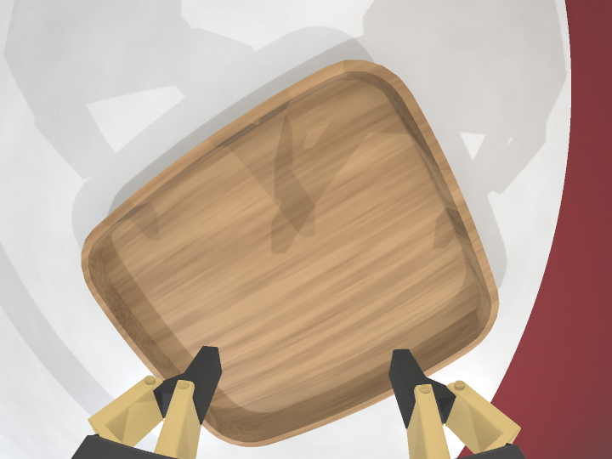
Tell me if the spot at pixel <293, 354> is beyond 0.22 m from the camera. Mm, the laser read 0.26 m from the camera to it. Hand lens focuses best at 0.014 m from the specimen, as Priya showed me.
yes
